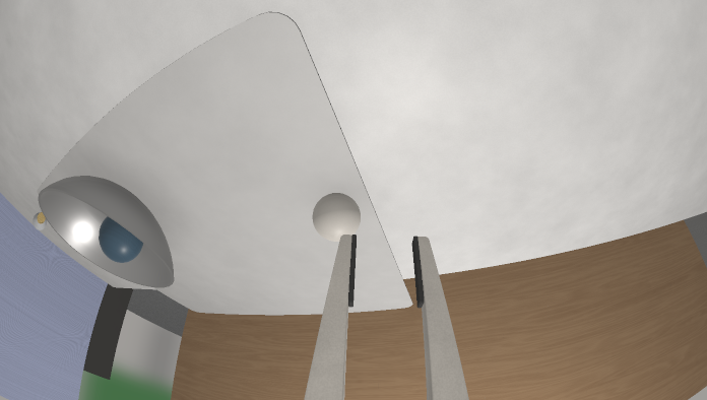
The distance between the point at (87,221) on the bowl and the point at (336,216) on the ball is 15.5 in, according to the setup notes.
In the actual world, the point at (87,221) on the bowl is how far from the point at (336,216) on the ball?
15.5 in.
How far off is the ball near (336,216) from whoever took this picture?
9.5 in.
